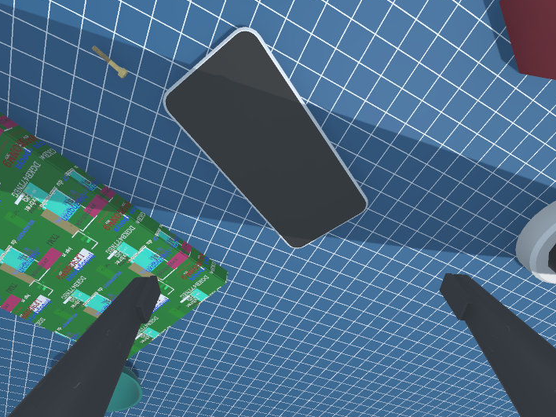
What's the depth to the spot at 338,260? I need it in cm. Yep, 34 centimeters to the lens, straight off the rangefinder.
34 centimeters.
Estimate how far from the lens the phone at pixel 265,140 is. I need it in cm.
Approximately 25 centimeters.
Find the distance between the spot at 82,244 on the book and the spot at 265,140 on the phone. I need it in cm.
Approximately 21 centimeters.
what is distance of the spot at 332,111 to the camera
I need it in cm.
Approximately 25 centimeters.
